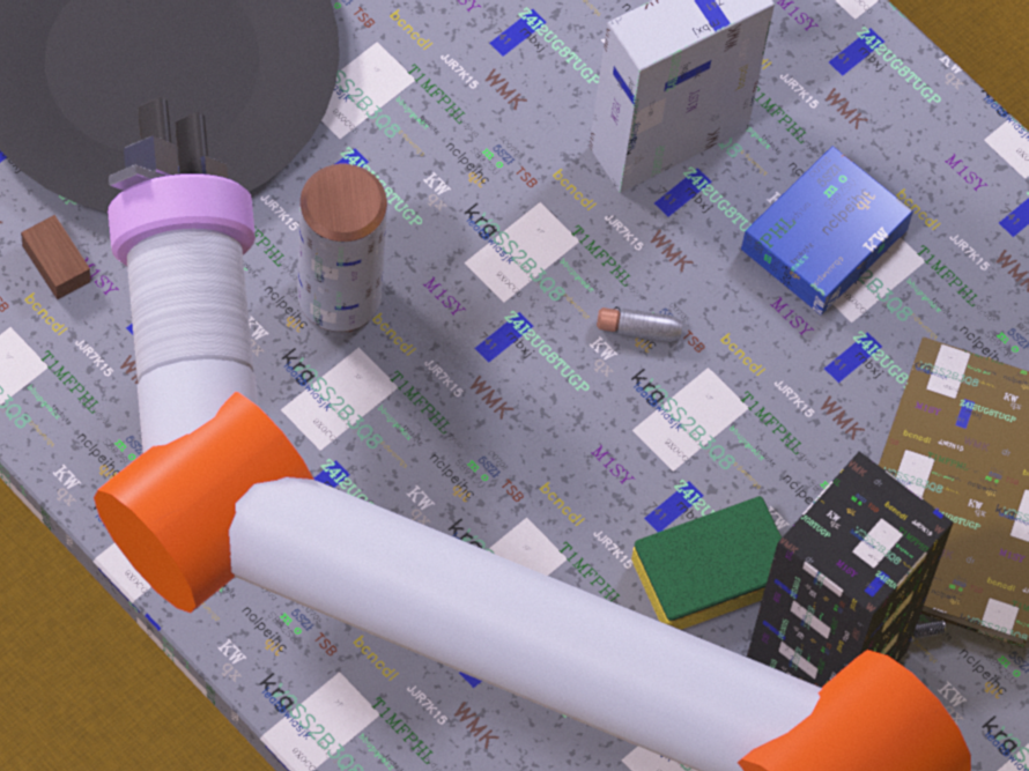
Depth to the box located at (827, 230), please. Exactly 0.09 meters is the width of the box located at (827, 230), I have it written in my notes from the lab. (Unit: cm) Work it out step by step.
Actual size ≈ 9.0 cm, as given
Endpoints: (777, 279), (875, 181)
Size in pixels = √((875 - 777)² + (279 - 181)²) = 139 px
Focal length ≈ 4580 px
Depth = focal length · actual size / size in pixels = 4580 · 9.0 / 139 = 296.5 cm
